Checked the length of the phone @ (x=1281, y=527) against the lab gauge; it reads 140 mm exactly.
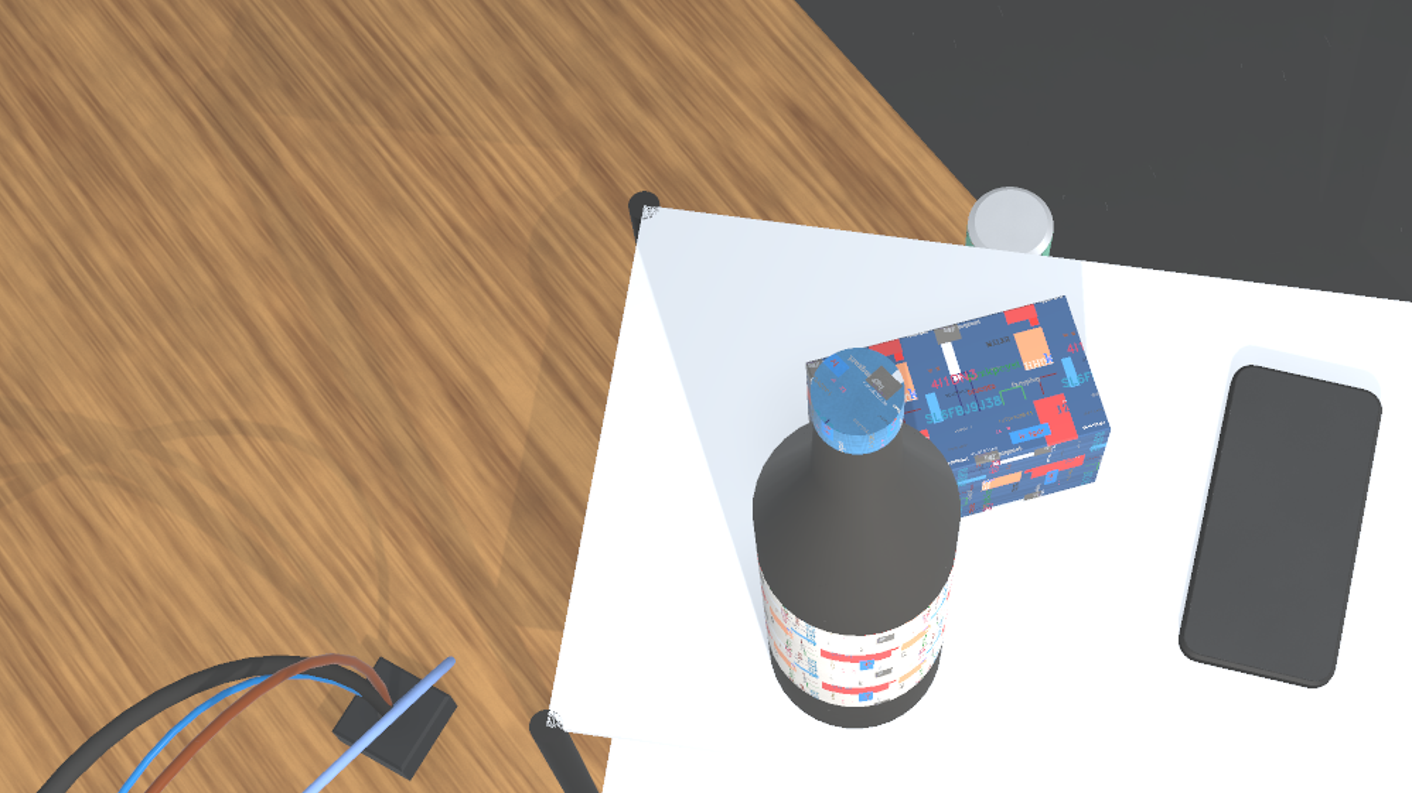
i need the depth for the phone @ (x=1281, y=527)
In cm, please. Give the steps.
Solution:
Physical size ~ 14.0 cm (from the question)
Edges: (1252, 675), (1313, 377)
Size in pixels = sqrt((1313 - 1252)**2 + (675 - 377)**2) = 304 px
Focal length ~ 2270 px
Depth = focal length * physical size / size in pixels = 2270 * 14.0 / 304 = 104.5 cm
